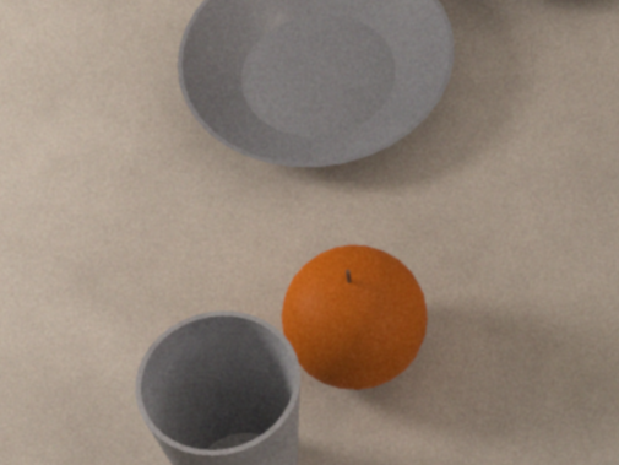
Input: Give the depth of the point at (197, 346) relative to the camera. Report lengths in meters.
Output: 1.087m
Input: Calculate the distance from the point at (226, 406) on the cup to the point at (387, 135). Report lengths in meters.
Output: 0.21m
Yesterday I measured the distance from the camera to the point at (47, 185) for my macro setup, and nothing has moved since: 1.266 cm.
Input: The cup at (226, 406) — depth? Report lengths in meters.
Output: 1.131m
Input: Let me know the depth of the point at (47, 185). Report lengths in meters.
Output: Roughly 1.266m. The 1.266 cm figure must have the wrong number or unit.
